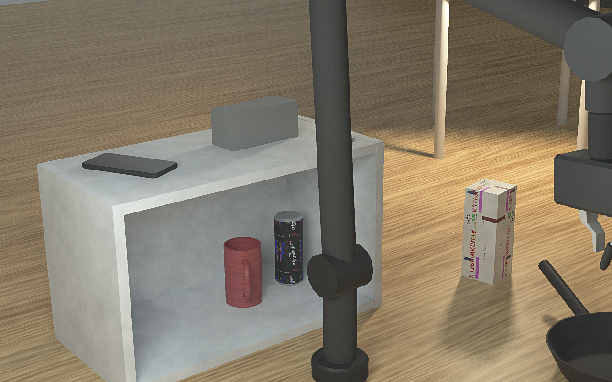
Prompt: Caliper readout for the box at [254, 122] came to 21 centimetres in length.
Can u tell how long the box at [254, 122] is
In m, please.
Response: 0.21 metres.

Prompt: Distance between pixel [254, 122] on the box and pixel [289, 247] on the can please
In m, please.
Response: Around 0.37 metres.

